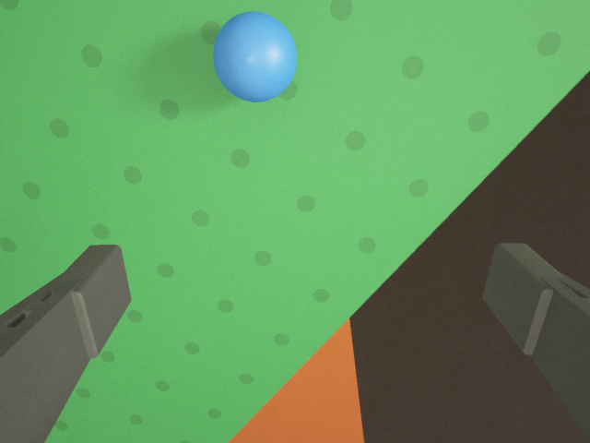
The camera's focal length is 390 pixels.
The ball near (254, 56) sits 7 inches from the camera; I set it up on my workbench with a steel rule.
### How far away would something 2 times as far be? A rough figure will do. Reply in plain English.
That comes to 14 inches.

